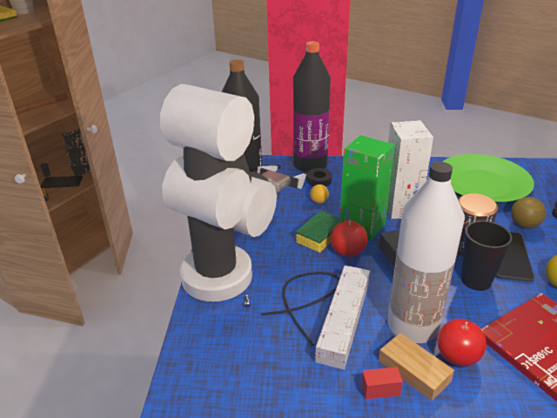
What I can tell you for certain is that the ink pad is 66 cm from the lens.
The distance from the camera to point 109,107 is 350.6 cm.
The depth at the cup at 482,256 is 92 cm.
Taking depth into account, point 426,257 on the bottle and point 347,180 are 32.3 cm apart.
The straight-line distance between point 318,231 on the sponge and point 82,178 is 136.5 cm.
